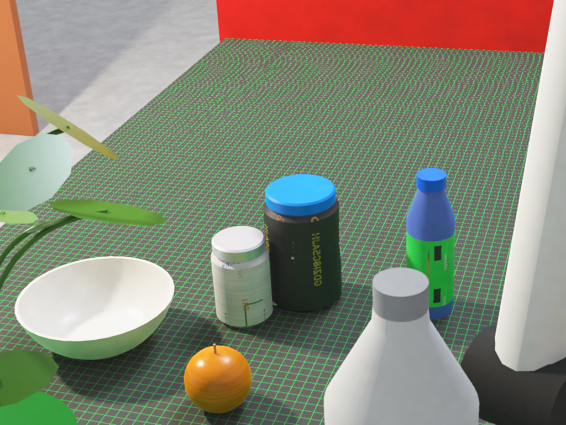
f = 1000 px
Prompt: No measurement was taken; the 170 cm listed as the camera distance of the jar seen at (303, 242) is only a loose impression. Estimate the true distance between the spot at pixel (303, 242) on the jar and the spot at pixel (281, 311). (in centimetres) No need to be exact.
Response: around 9 cm

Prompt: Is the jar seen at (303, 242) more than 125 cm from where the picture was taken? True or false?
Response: false

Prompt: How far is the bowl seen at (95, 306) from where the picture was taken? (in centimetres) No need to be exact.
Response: around 110 cm

